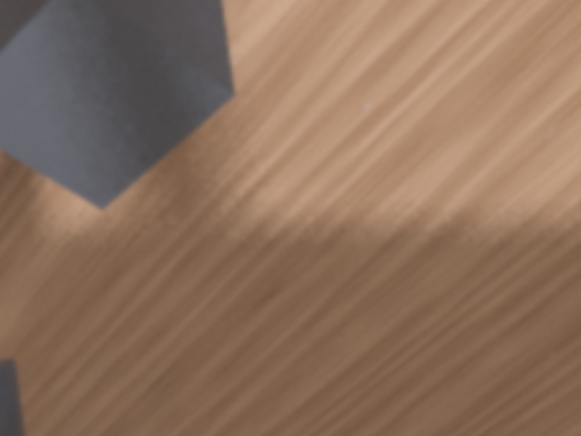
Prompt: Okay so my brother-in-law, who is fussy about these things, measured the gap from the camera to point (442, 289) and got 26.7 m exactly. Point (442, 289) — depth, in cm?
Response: 26.7 m can't be right. It looks like about 26.7 cm.

